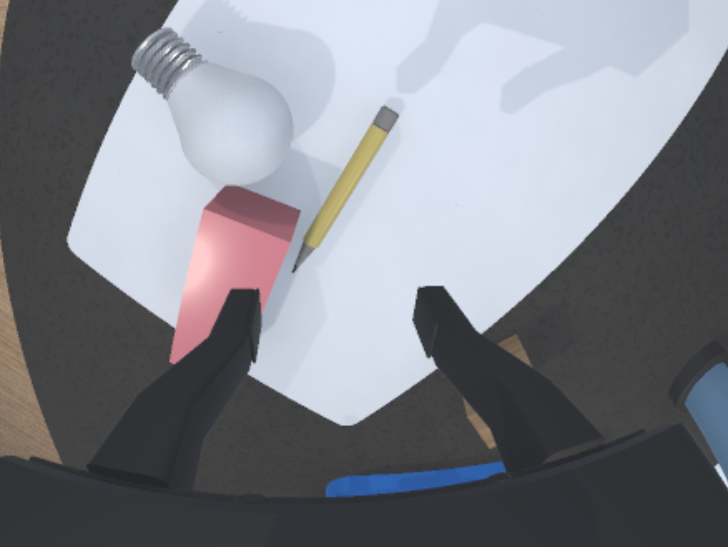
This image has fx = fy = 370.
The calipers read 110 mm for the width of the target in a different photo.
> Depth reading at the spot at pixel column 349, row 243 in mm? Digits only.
203
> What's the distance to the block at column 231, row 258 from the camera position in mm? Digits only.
162
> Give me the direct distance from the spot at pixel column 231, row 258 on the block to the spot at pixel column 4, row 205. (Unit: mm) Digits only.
210
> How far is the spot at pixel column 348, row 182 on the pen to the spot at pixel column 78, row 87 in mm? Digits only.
167
